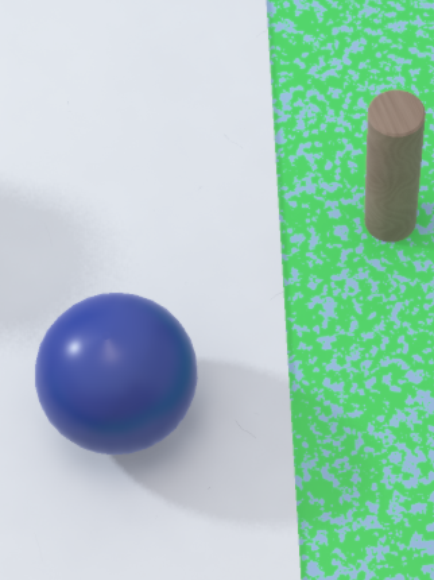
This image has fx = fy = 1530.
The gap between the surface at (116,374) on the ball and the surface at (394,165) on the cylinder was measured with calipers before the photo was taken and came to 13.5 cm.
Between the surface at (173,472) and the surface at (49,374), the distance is 6.7 cm.
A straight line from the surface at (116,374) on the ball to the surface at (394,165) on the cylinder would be 13.5 cm long.
